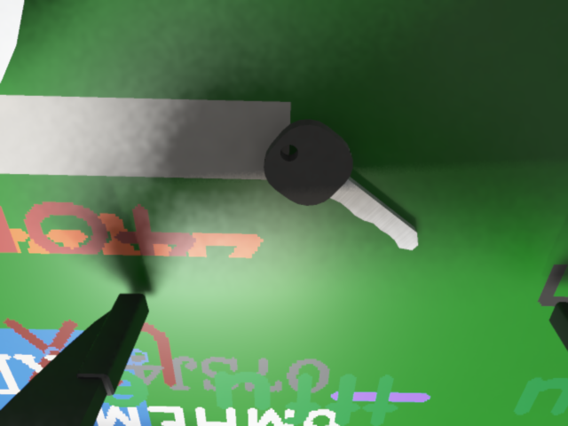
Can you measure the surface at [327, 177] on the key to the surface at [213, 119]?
29 mm
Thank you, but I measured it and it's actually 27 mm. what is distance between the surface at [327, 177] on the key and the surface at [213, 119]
27 mm
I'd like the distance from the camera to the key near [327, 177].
94 mm
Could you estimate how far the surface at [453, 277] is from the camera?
112 mm
